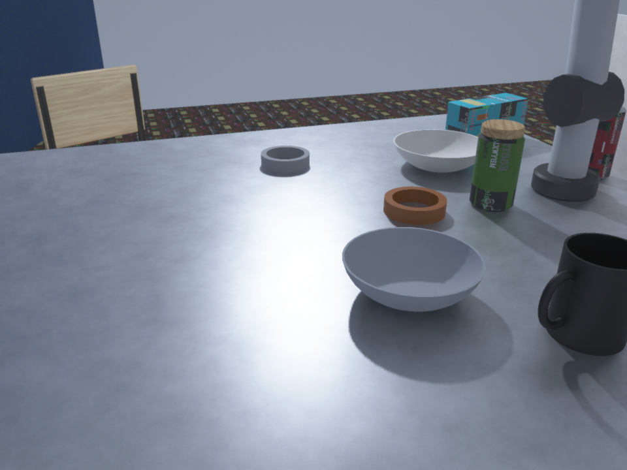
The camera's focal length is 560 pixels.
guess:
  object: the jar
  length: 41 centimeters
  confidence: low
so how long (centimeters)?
About 14.9 centimeters.
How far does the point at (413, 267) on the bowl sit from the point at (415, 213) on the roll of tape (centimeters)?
About 14.9 centimeters.
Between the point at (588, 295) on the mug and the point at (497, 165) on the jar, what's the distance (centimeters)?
About 35.5 centimeters.
